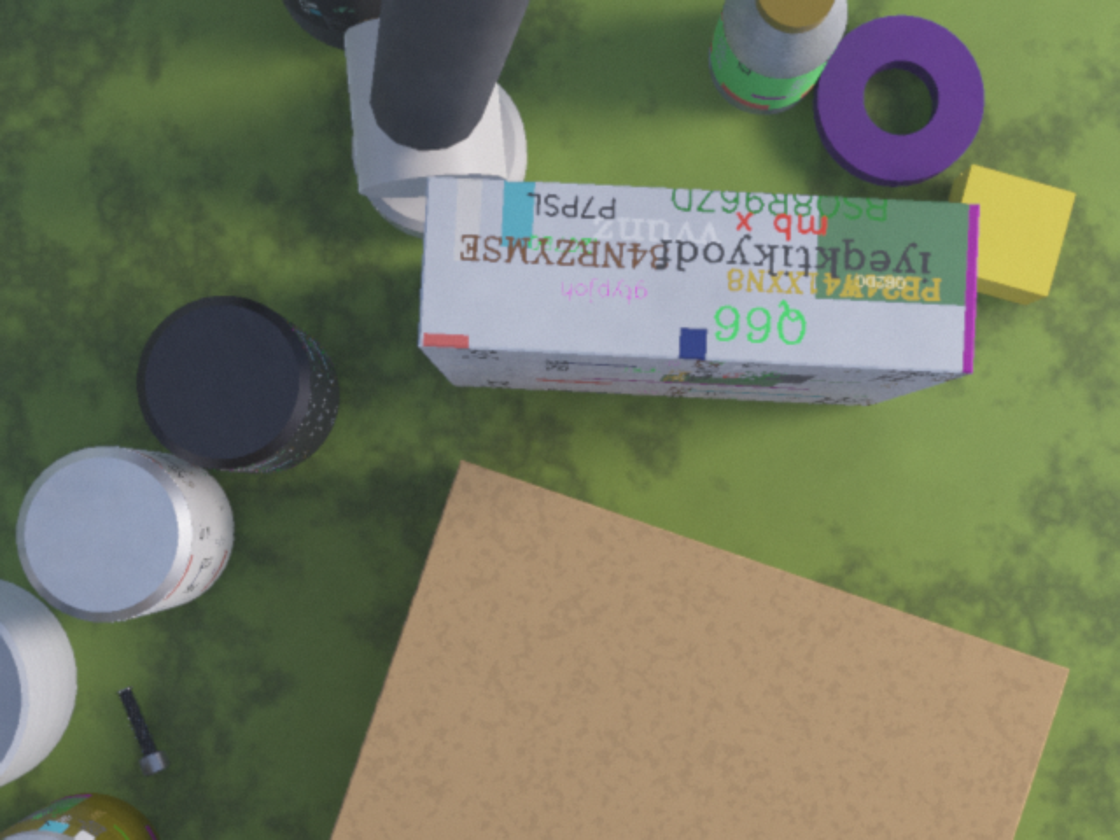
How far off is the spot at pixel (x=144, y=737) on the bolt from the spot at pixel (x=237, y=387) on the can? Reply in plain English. About 18.9 cm apart.
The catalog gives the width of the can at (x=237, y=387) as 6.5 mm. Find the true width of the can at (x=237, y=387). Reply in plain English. It looks closer to 6.5 cm, so I'd double-check that 6.5 mm.
